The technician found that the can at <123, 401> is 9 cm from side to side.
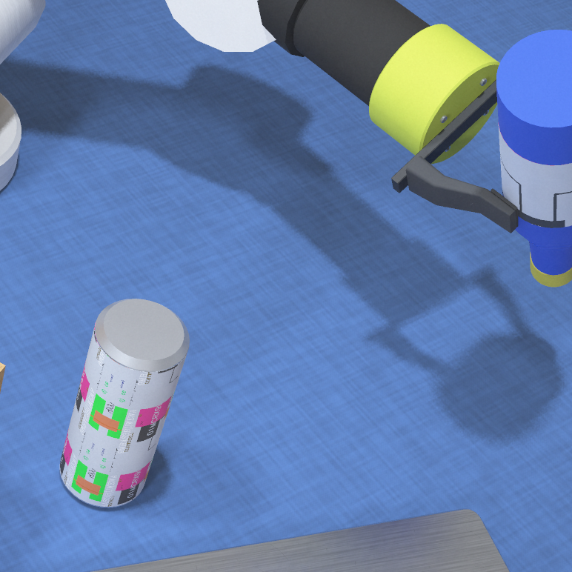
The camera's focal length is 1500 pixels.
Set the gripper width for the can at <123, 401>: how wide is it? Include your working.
Physical size ≈ 9.0 cm (as stated)
There's nothing to calculate: the width is 9.0 cm.
